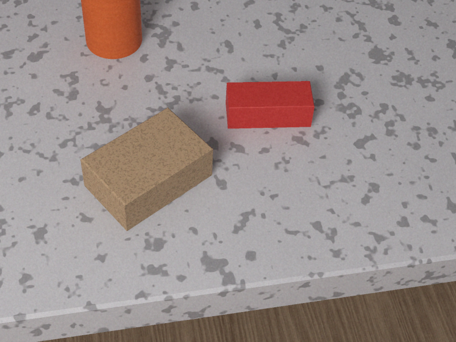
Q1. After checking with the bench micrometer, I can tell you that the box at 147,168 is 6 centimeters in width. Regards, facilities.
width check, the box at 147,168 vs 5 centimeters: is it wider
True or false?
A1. True.

